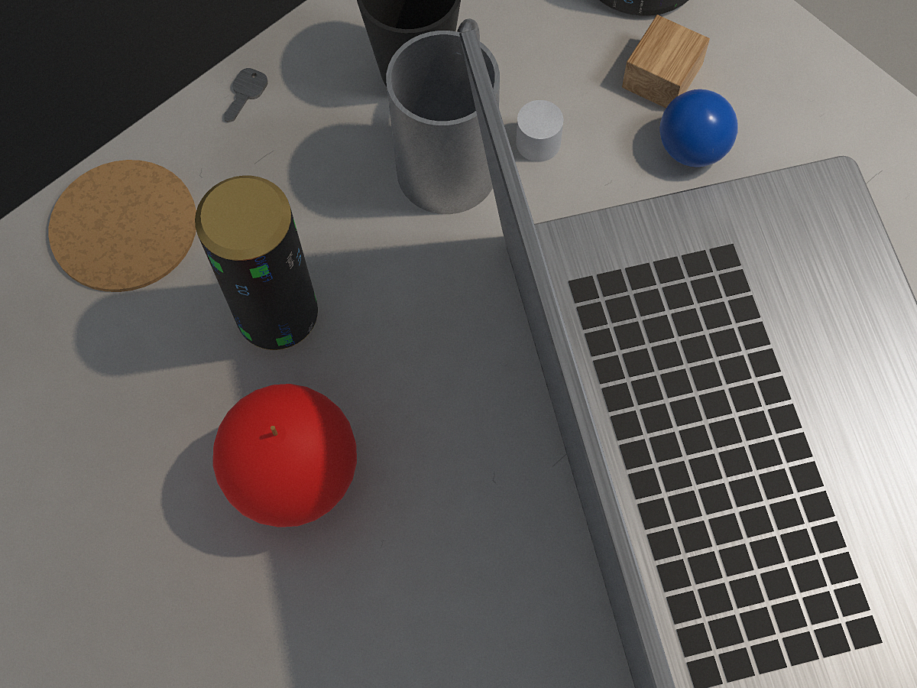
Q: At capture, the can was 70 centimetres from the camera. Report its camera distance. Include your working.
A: Distance: about 70.0 cm (from the question)
So the depth is 70.0 cm.
